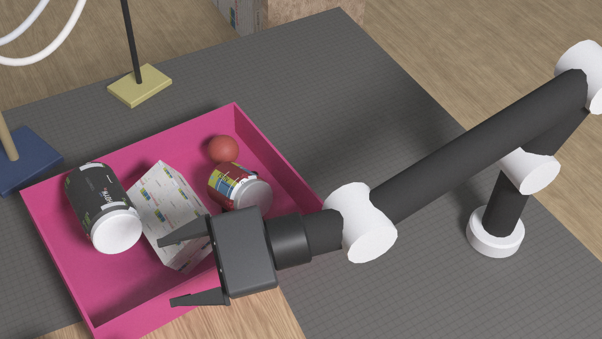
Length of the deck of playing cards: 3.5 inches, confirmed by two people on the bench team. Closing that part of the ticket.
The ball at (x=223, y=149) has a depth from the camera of 46.3 inches.
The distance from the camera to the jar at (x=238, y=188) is 41.5 inches.
